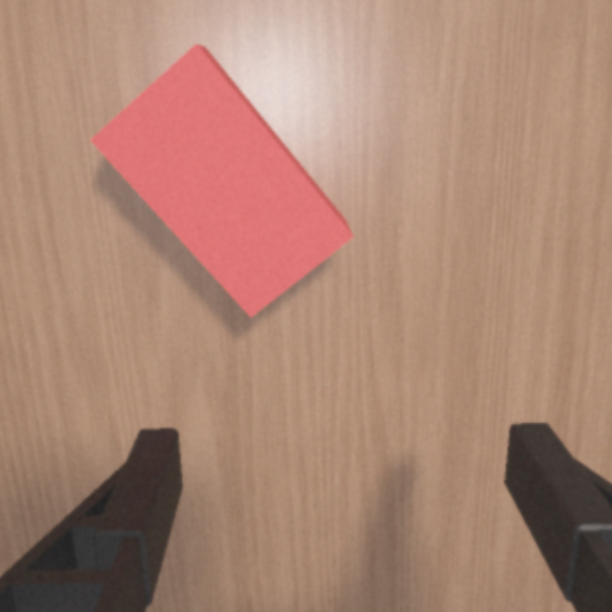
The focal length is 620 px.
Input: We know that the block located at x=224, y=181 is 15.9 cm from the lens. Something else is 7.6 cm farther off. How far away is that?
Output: 23.5 cm
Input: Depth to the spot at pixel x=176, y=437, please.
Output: 13.6 cm
